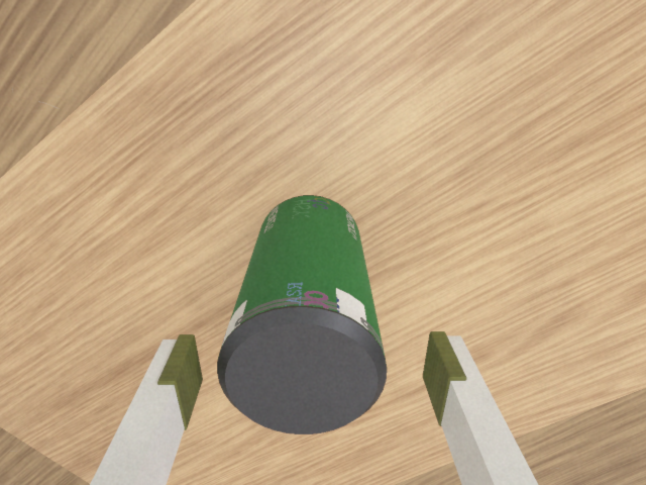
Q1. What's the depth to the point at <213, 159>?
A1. 0.229 m.

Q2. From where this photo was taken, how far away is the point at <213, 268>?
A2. 0.263 m.

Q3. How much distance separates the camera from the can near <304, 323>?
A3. 0.132 m.

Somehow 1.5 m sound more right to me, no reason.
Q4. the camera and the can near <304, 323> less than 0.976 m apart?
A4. Yes.

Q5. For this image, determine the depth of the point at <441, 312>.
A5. 0.281 m.

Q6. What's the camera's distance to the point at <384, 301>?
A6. 0.277 m.

